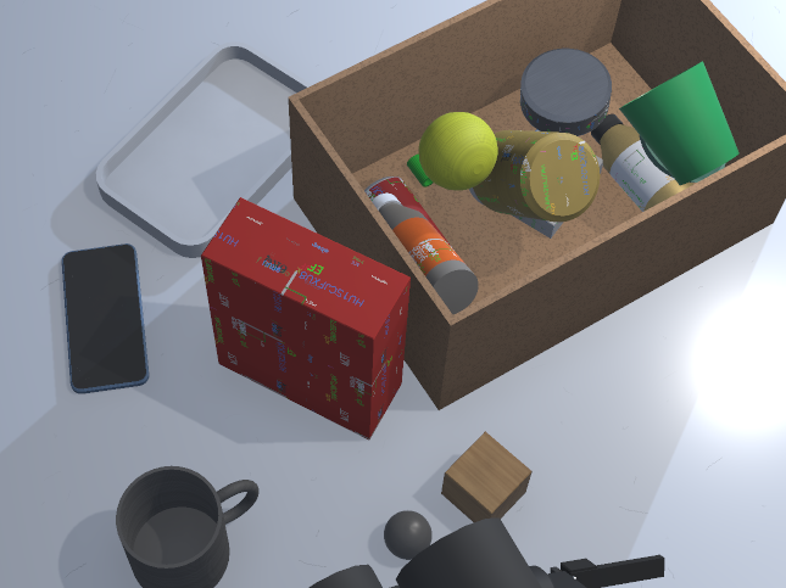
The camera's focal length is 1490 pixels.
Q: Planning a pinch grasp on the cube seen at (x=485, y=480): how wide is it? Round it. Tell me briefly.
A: I'd estimate 6 cm.
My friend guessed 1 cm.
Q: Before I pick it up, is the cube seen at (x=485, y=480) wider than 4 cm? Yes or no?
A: yes
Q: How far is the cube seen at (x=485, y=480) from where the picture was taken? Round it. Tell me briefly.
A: Close to 124 cm.
